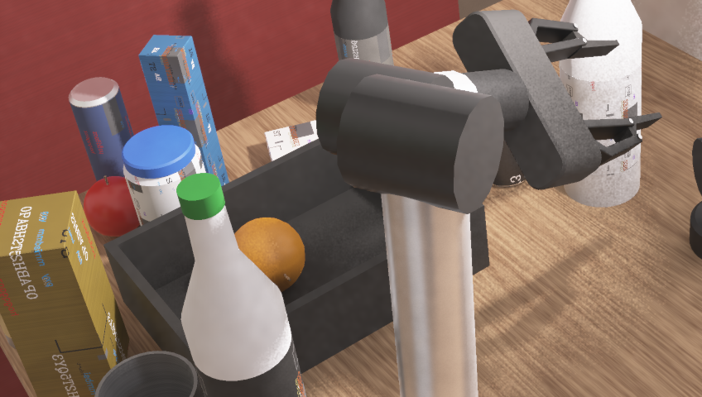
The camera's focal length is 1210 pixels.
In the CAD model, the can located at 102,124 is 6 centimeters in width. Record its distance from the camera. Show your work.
Physical size ≈ 6.0 cm (as stated)
Edges: (81, 136), (128, 120)
Size in pixels = √((128 − 81)² + (136 − 120)²) = 50 px
Distance = focal length × physical size / size in pixels = 1210 × 6.0 / 50 = 145.2 cm
